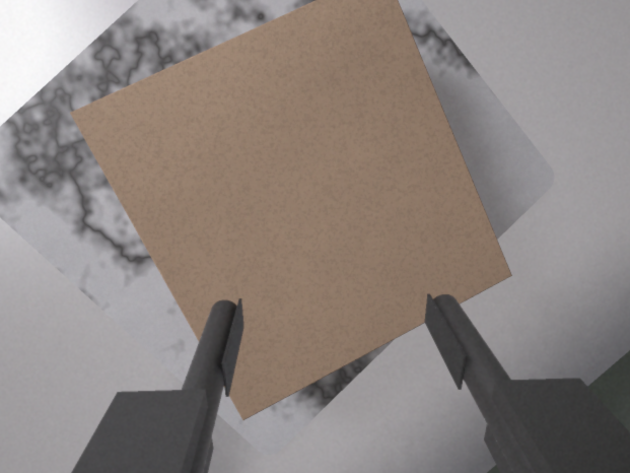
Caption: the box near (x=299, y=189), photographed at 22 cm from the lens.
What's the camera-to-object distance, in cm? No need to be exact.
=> 22 cm
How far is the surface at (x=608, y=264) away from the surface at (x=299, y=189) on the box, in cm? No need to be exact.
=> 28 cm
